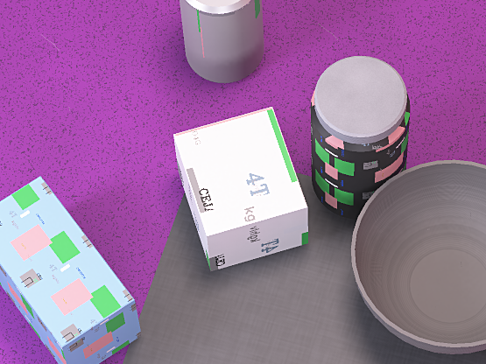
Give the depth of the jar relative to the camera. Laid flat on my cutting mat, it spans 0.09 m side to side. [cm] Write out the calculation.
True size = 9.0 cm (your figure)
Endpoints: (311, 137), (407, 137)
Apparent size = 407 - 311 = 96 px
Focal length ~ 2270 px
Distance from the camera = focal length * true size / apparent size = 2270 * 9.0 / 96 = 212.8 cm
